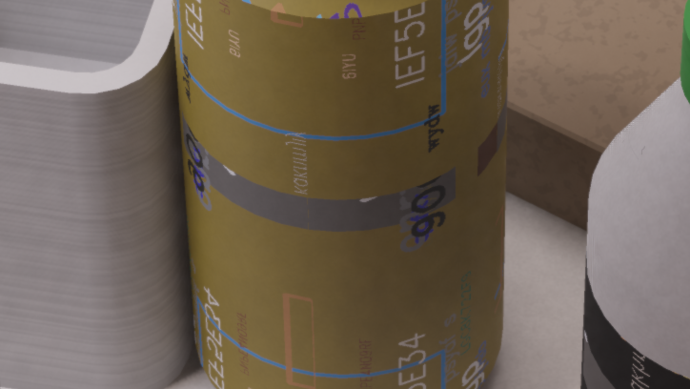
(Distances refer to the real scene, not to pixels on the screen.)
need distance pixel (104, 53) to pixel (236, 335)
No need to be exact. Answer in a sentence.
A straight line from pixel (104, 53) to pixel (236, 335) would be 11 centimetres long.

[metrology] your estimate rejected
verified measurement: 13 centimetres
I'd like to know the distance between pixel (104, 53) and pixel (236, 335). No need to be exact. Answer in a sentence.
The straight-line distance between pixel (104, 53) and pixel (236, 335) is 13 centimetres.

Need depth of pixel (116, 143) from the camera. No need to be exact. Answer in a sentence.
Along the camera's viewing axis, pixel (116, 143) is 87 centimetres out.

